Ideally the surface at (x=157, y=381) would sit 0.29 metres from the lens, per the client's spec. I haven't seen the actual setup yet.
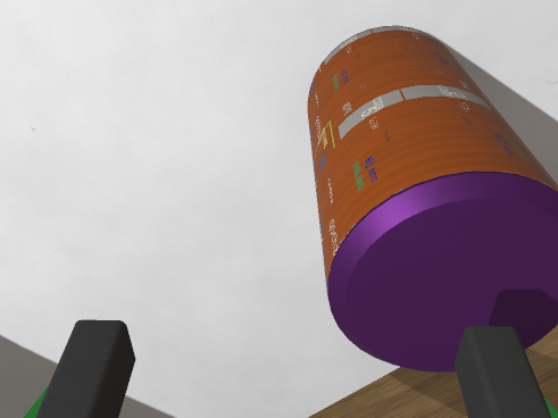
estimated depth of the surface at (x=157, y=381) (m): 0.339
